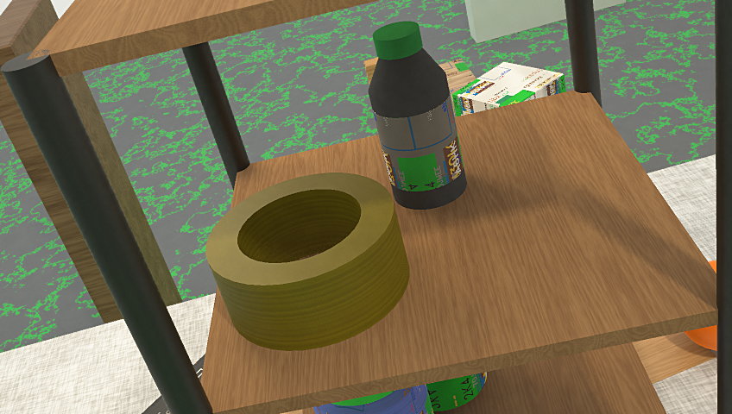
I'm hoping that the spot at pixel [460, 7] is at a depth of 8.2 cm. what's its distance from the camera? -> roughly 410.2 cm
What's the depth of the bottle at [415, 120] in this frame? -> roughly 52.9 cm
